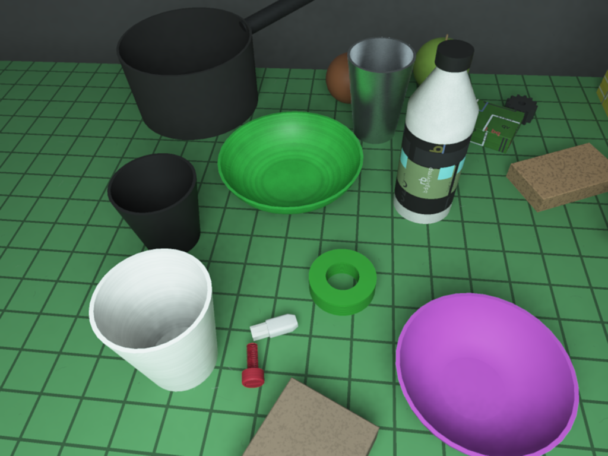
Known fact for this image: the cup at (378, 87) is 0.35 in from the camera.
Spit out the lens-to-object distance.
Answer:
That 0.35 in doesn't fit this picture. I'd estimate 20.9 in.
